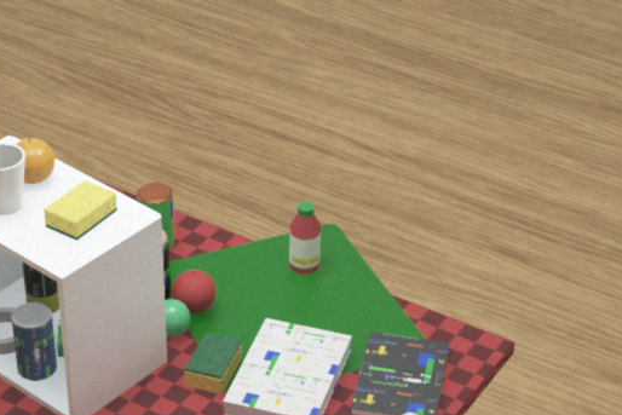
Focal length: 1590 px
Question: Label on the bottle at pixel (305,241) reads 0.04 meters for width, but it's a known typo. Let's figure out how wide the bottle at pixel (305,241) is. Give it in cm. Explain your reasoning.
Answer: Distance from the camera: about 288.6 cm
Opposite edges: (289, 238), (320, 238)
Size in the image = 320 - 289 = 31 px
Actual size = distance from the camera * size in the image / focal length = 288.6 * 31 / 1590 = 5.6 cm
